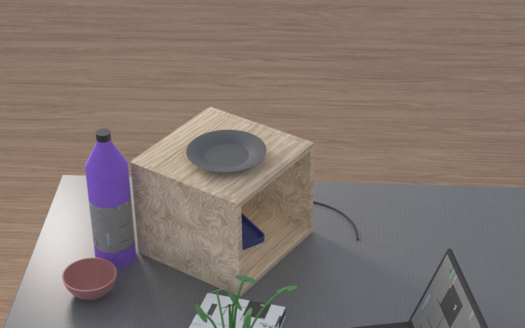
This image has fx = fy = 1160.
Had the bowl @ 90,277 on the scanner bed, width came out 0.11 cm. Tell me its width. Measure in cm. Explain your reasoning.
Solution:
0.11 cm can't be right, so I'll go by the picture.
Depth ≈ 239.7 cm
Endpoints: (62, 278), (115, 278)
Apparent size = 115 − 62 = 53 px
Physical size = depth × apparent size / focal length = 239.7 × 53 / 1160 = 11.0 cm
